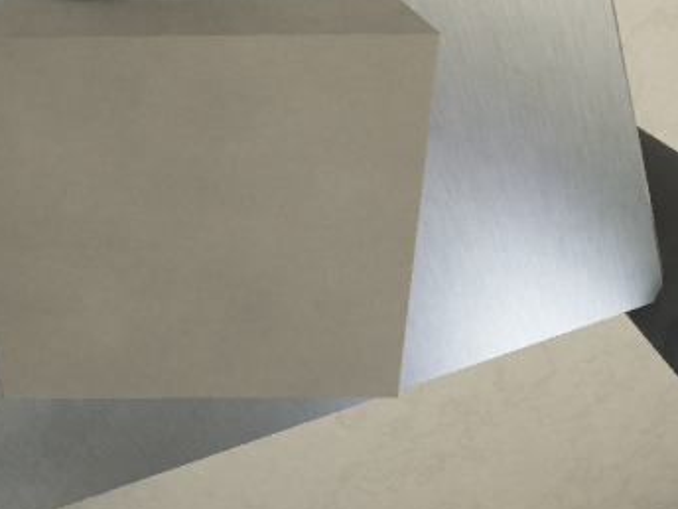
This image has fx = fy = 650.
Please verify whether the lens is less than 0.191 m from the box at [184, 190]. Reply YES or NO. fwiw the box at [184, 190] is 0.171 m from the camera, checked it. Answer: YES
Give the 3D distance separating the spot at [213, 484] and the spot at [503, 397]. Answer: It comes to 0.542 m.
